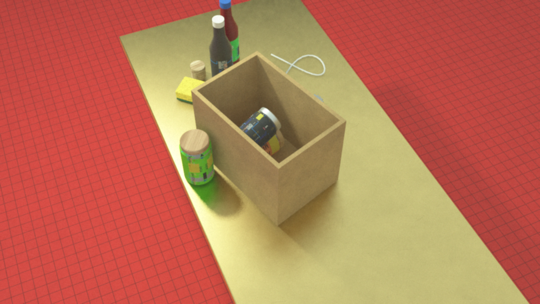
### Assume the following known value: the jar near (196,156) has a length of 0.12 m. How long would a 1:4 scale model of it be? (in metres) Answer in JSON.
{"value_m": 0.03}

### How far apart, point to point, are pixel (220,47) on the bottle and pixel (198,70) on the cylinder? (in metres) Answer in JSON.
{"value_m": 0.12}

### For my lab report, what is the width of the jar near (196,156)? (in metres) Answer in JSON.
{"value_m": 0.06}

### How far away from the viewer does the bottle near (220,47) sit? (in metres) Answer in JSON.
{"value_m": 1.37}

